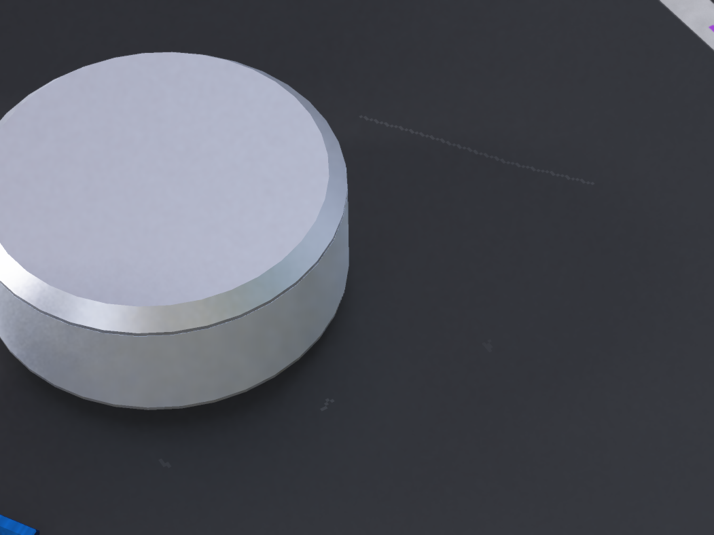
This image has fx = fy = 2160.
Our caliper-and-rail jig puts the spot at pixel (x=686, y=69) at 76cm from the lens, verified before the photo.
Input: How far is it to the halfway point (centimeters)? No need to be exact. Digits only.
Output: 38
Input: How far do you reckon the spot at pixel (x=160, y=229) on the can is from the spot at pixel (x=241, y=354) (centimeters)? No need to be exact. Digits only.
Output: 4
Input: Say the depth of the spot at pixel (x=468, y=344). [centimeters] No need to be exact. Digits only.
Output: 68
